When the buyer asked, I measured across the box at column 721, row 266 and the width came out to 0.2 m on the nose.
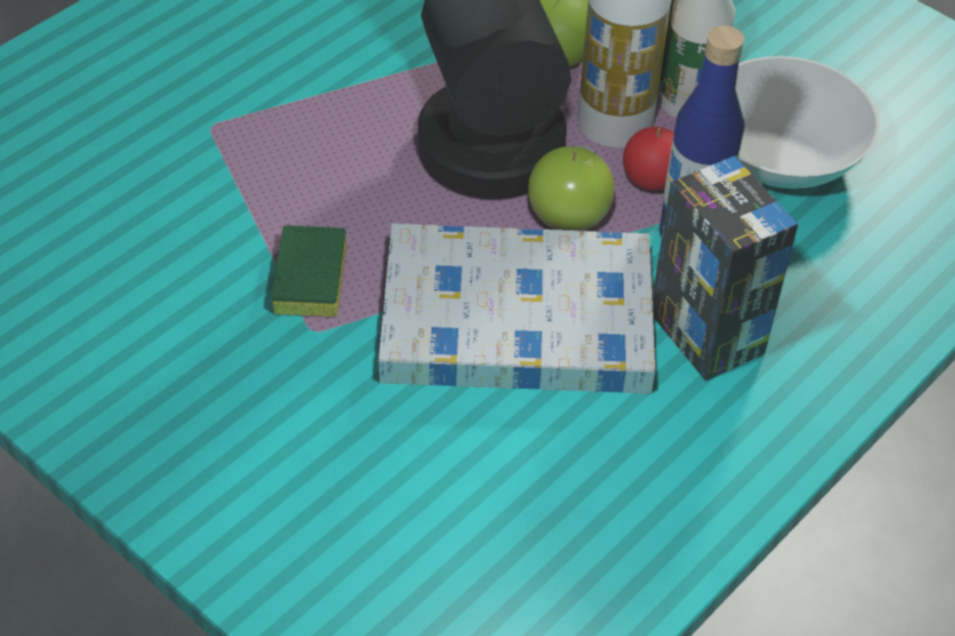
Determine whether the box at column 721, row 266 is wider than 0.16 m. Yep.
